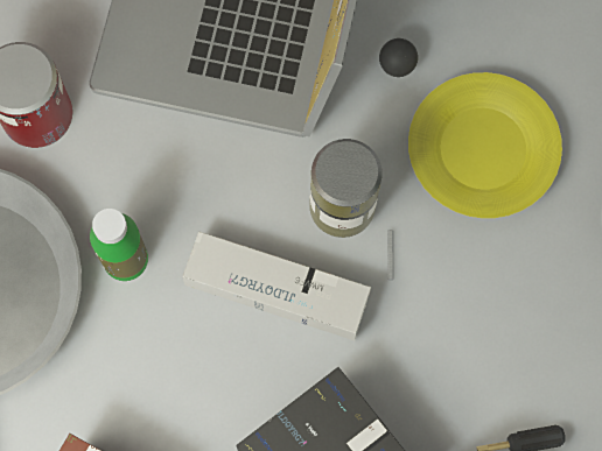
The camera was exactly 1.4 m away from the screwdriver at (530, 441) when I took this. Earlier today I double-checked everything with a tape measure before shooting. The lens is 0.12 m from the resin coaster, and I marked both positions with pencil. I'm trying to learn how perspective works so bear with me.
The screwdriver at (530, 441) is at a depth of 1.4 m.
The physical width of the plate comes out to 0.16 m.
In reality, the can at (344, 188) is 0.06 m wide.
